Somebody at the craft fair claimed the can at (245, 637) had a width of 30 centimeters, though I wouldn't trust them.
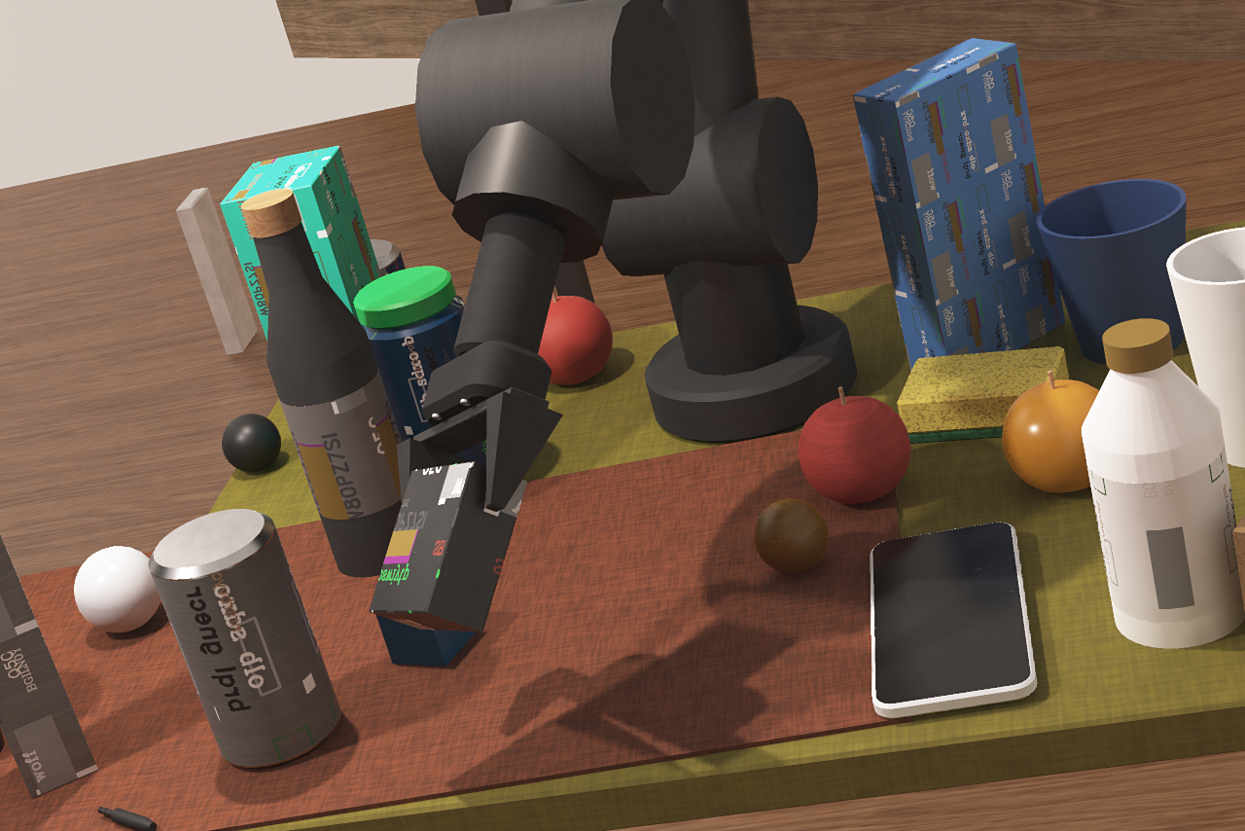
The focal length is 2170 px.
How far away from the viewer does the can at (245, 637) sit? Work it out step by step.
Real size ≈ 6.4 cm
Edge pixels: (185, 662), (306, 617)
Size in the image = √((306 - 185)² + (662 - 617)²) = 129 px
Depth = focal length · real size / size in the image = 2170 · 6.4 / 129 = 107.7 cm
